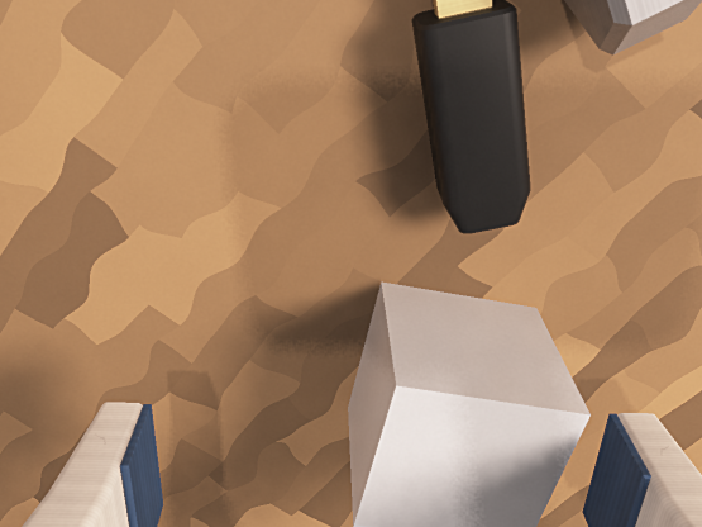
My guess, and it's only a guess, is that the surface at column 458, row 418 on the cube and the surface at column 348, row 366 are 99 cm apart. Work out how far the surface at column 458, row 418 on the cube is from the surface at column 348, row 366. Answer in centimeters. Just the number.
3.9
